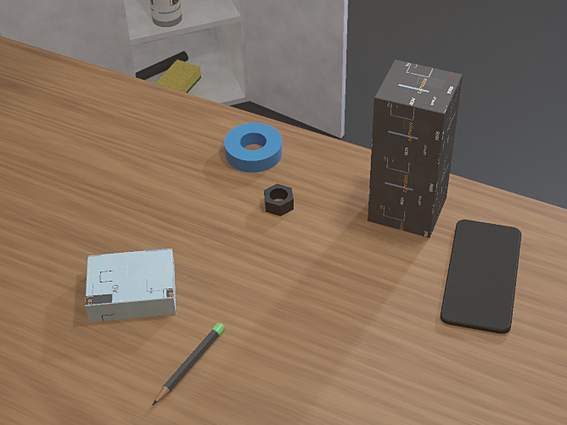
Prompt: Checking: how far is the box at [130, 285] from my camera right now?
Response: 1037 mm.

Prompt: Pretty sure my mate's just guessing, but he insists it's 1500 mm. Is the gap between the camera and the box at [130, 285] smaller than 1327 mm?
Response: Yes.

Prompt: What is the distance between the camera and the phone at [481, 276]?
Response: 1060 mm.

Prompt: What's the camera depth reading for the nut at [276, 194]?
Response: 1156 mm.

